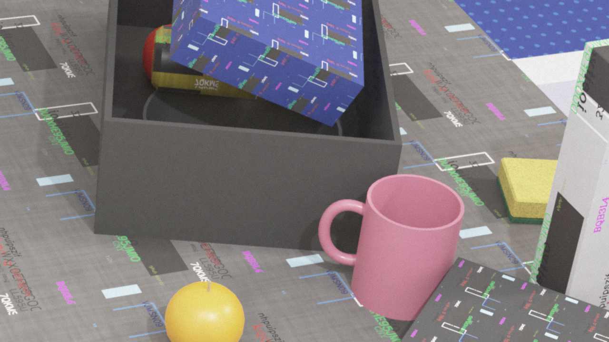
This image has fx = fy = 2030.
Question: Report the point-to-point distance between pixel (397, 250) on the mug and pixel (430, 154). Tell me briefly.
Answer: Pixel (397, 250) on the mug and pixel (430, 154) are 0.29 metres apart.

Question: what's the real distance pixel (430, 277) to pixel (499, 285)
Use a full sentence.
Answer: The direct distance between pixel (430, 277) and pixel (499, 285) works out to 0.06 metres.

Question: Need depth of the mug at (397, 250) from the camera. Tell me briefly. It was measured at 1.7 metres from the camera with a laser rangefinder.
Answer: The camera depth at the mug at (397, 250) is 1.7 metres.

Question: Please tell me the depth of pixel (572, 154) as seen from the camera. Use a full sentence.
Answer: Seen from the camera, pixel (572, 154) lies at a depth of 1.67 metres.

